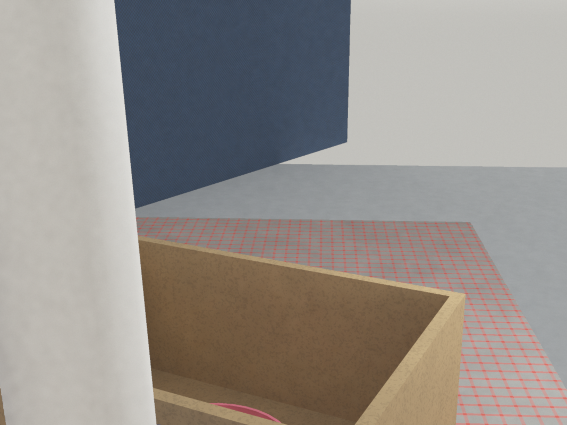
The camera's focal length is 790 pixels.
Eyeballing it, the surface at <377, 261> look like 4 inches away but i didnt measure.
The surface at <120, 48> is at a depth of 156.8 inches.
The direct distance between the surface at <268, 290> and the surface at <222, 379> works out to 5.5 inches.
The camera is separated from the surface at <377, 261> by 52.9 inches.
